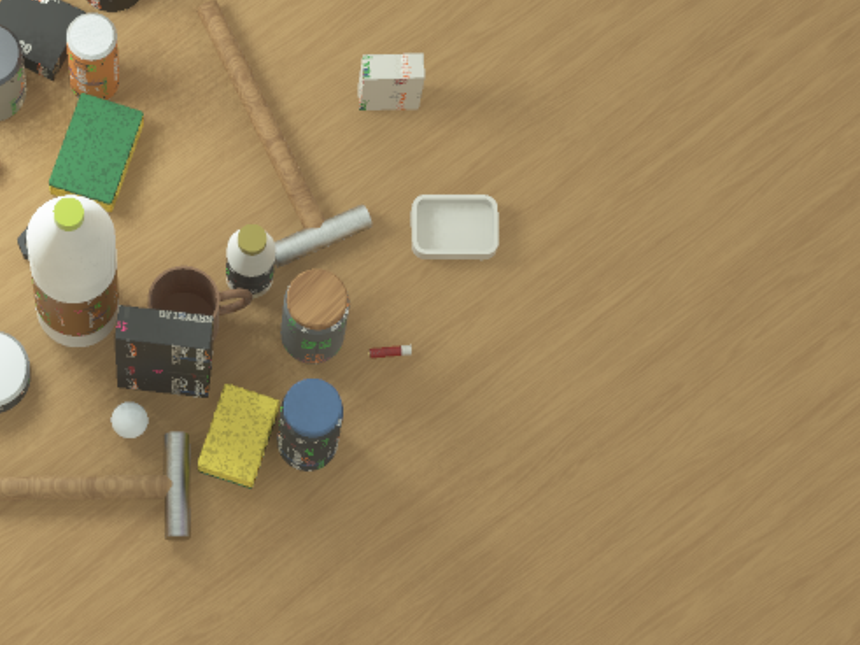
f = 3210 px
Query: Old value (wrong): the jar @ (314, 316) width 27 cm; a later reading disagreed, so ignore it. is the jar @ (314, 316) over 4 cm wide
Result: yes
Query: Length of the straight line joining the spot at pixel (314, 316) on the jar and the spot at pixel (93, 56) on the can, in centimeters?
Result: 36 cm
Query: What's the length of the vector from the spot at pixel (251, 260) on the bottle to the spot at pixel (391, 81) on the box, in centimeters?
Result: 25 cm
